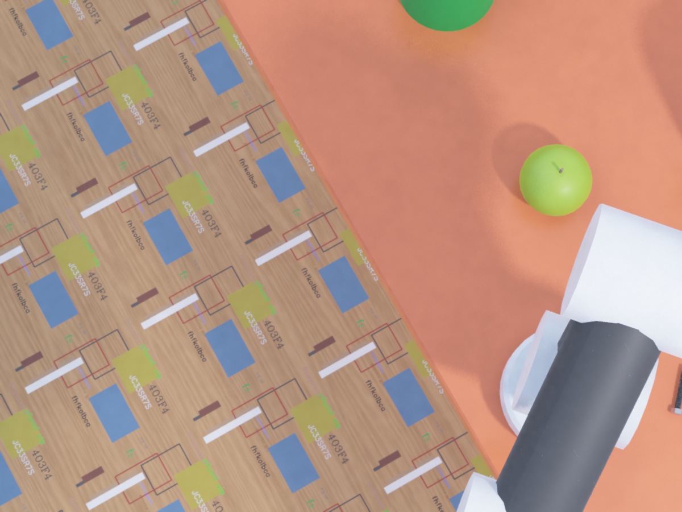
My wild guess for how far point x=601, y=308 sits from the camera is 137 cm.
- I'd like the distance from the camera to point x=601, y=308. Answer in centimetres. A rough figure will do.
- 98 cm
